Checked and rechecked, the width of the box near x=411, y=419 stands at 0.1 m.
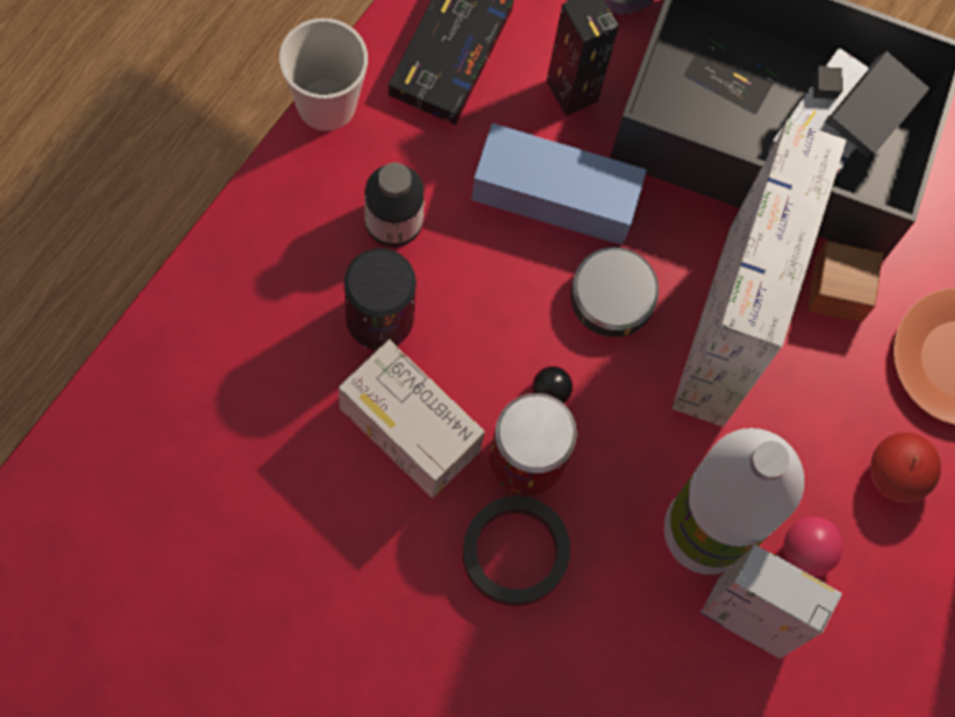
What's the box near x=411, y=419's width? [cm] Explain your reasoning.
Actual span = 10.0 cm (your figure)
Answer: 10.0 cm
